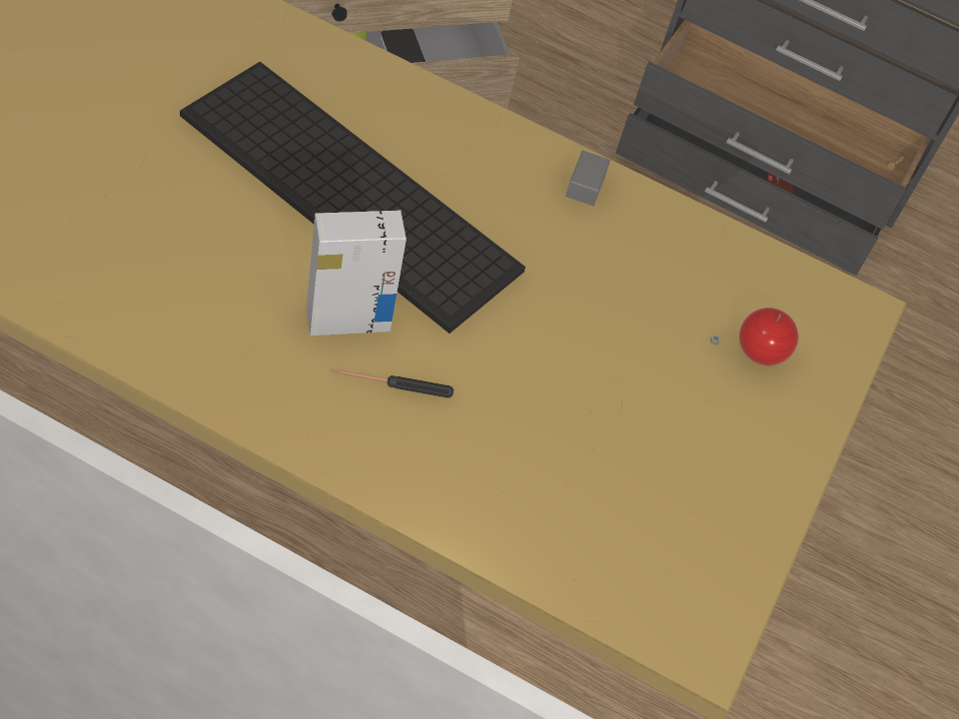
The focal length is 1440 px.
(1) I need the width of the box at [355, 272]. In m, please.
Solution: 0.09 m
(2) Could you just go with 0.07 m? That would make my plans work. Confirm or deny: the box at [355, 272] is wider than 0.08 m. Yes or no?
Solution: Yes
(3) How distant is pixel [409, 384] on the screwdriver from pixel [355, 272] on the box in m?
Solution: 0.14 m
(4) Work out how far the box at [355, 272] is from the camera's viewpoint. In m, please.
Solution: 1.48 m
